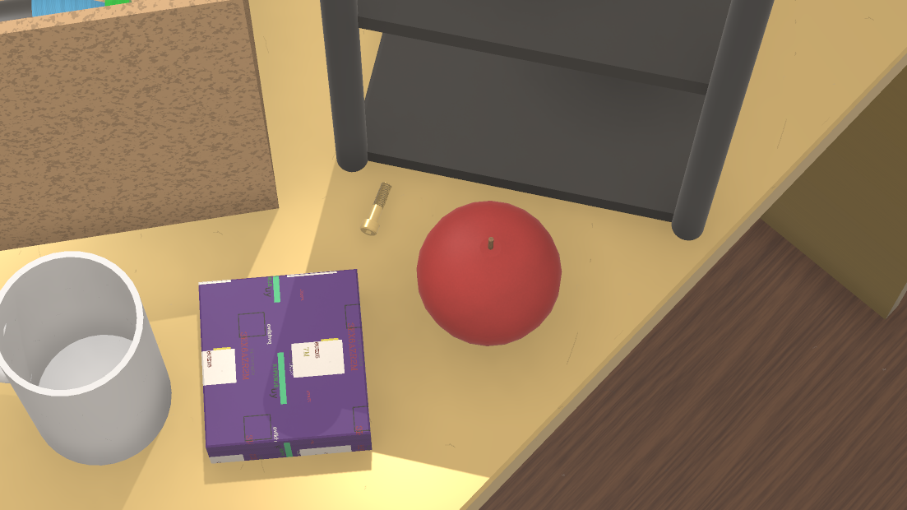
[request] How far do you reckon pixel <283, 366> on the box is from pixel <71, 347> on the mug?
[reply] about 0.114m
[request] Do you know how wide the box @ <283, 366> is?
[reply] about 0.079m
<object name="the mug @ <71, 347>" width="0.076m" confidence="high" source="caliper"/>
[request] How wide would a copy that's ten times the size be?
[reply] 0.76m
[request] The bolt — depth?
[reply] about 1.029m
